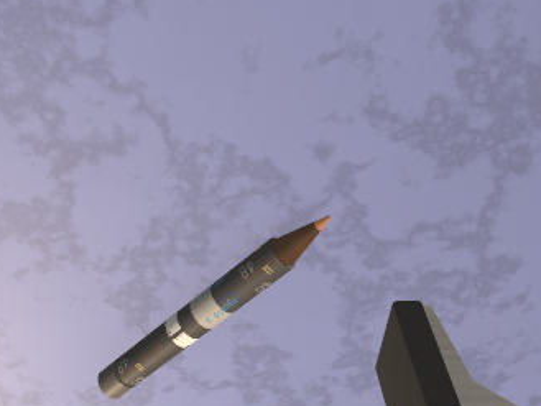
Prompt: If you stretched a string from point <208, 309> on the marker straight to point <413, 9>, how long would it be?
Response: roughly 0.118 m

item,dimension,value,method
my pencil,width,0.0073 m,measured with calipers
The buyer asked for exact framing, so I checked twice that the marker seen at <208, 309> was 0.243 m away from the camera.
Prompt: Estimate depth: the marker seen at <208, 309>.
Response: 0.243 m

